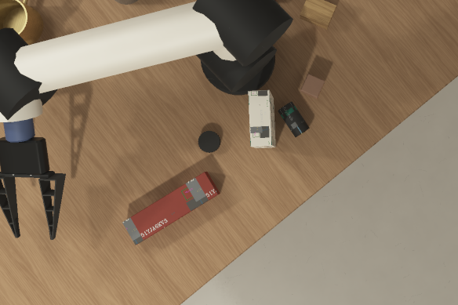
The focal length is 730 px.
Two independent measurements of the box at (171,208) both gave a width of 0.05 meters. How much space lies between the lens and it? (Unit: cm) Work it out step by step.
True size = 5.0 cm (from the question)
Edges: (164, 197), (177, 219)
Size in pixels = sqrt((177 - 164)^2 + (219 - 197)^2) = 26 px
Distance = focal length * true size / size in pixels = 730 * 5.0 / 26 = 140.4 cm
